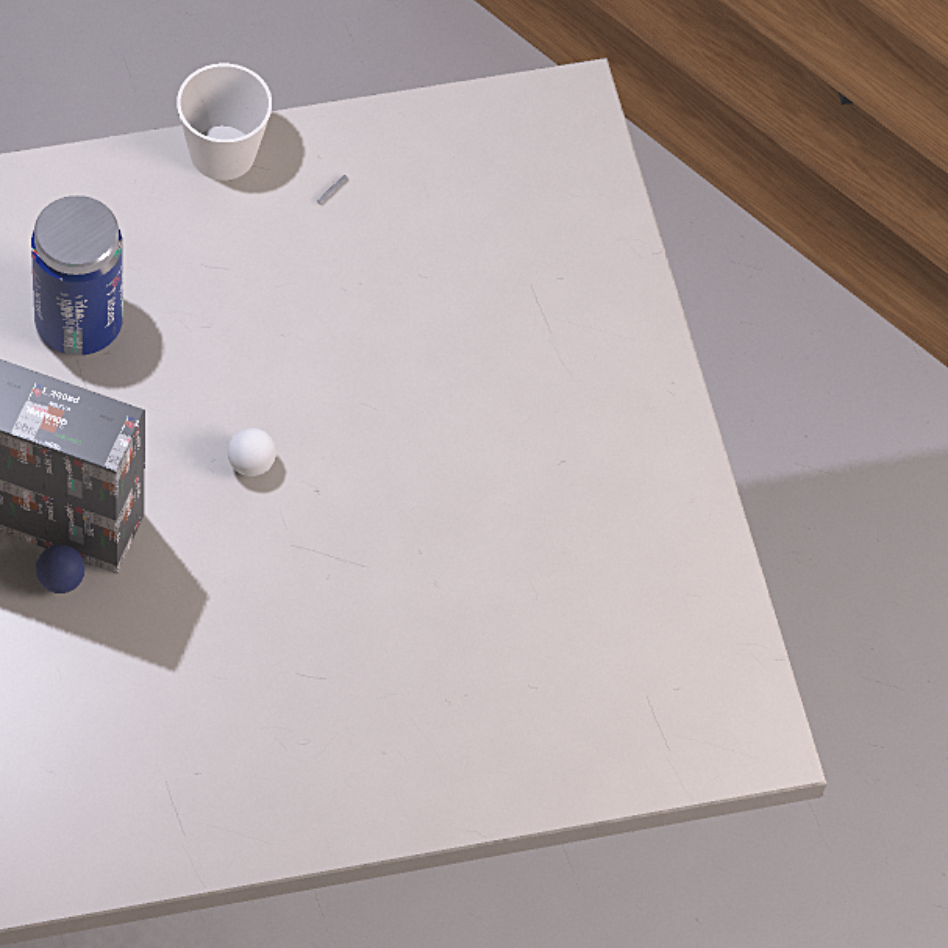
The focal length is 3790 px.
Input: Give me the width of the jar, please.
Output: 0.07 metres
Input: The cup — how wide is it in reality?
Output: 0.07 metres
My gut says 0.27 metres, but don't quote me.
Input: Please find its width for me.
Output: 0.07 metres
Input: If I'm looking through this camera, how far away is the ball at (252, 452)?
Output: 3.08 metres
